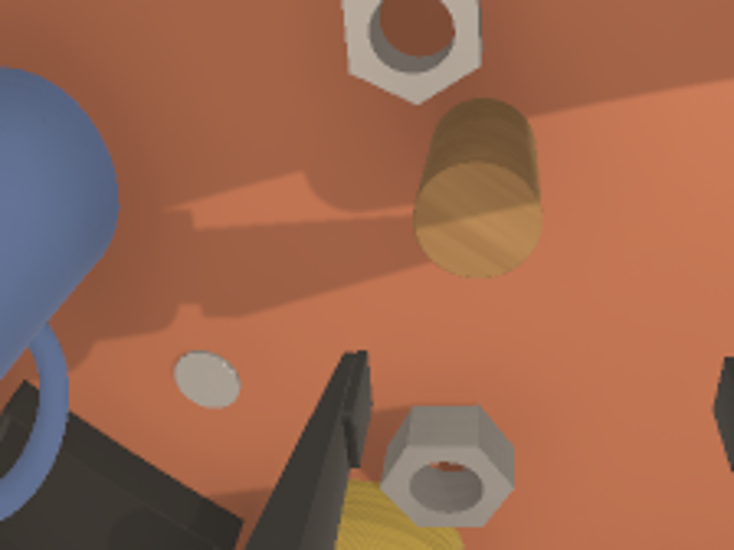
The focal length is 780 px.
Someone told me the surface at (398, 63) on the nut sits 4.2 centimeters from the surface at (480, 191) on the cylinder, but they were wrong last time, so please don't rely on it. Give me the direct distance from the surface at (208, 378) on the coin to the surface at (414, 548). 9.2 centimeters
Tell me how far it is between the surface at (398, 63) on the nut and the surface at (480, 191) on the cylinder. 4.6 centimeters
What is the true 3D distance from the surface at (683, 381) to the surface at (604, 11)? 12.4 centimeters
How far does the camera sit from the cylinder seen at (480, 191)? 16.4 centimeters
